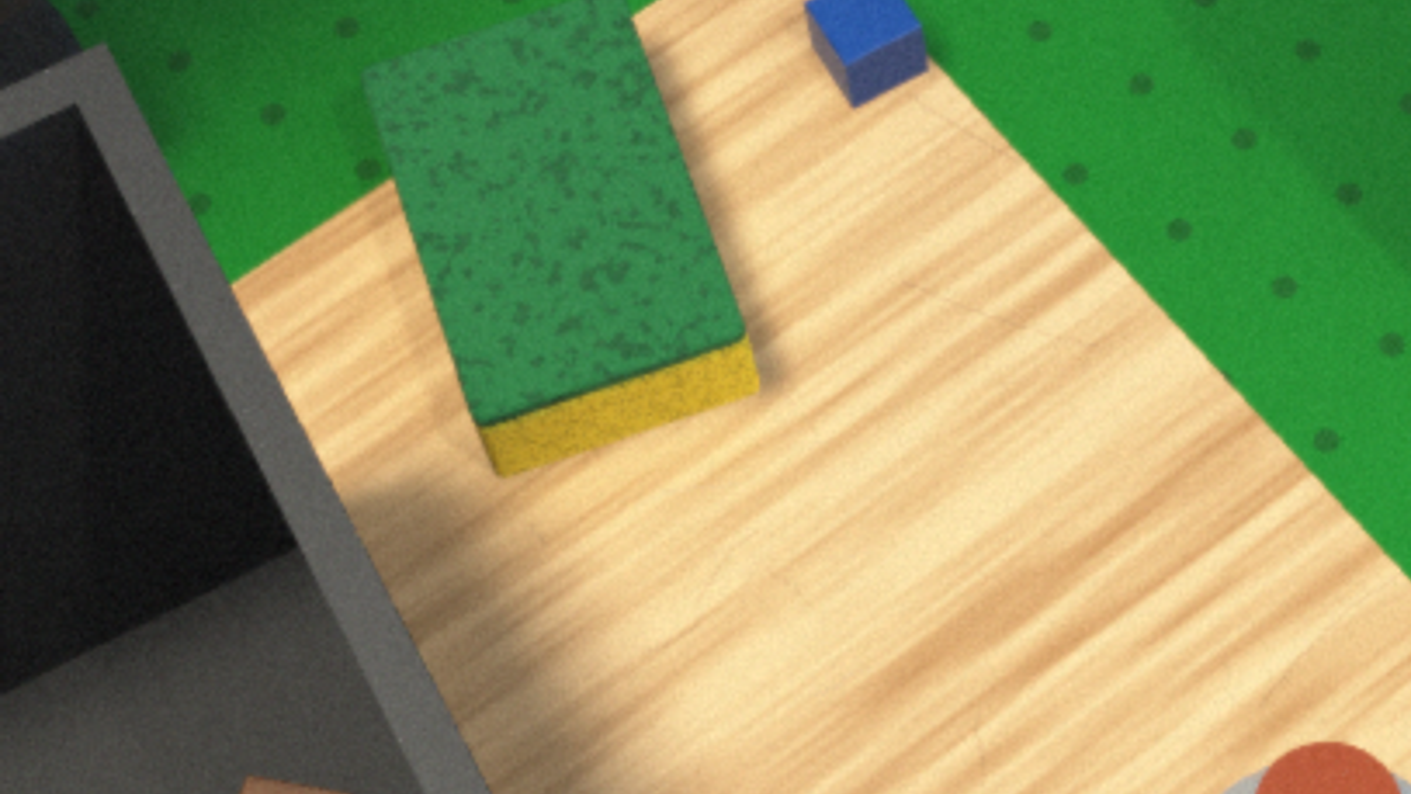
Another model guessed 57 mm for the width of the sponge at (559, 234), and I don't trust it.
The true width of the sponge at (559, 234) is 72 mm.
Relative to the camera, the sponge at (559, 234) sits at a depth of 974 mm.
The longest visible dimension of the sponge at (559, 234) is 118 mm.
